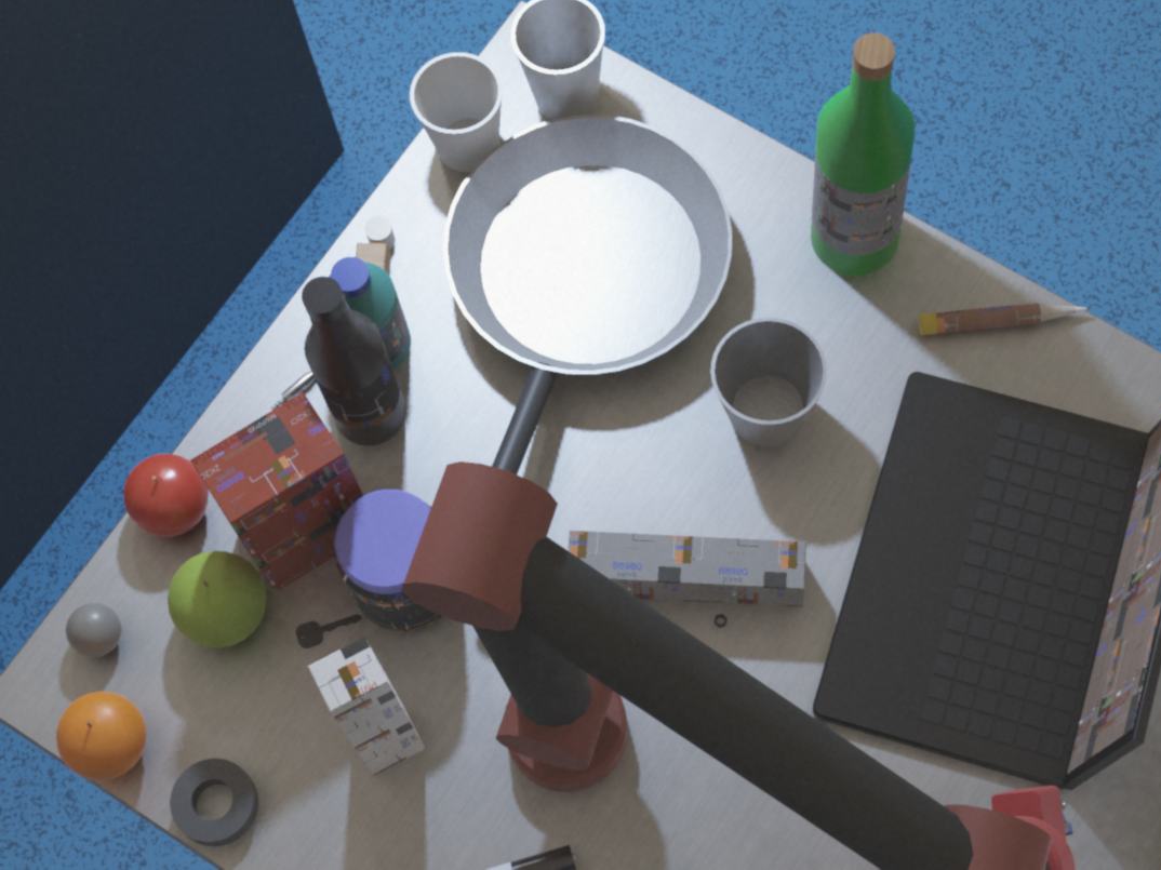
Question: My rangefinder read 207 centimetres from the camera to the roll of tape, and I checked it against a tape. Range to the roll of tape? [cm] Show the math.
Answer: Distance = 207.0 cm (given)
There's nothing to calculate: the depth is 207.0 cm.
